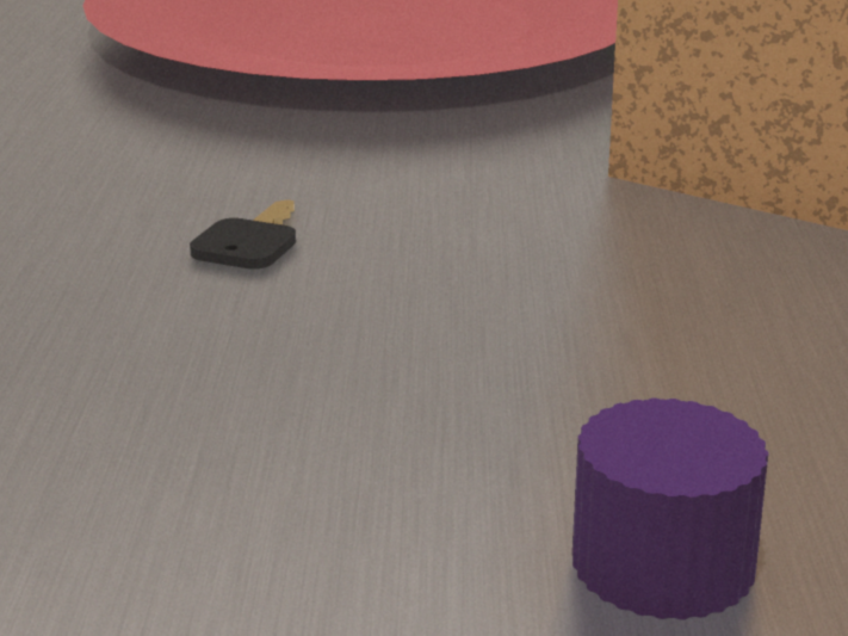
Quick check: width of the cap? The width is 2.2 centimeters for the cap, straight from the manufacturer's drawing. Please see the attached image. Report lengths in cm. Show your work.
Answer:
Real size ≈ 2.2 cm (given)
There's nothing to calculate: the width is 2.2 cm.
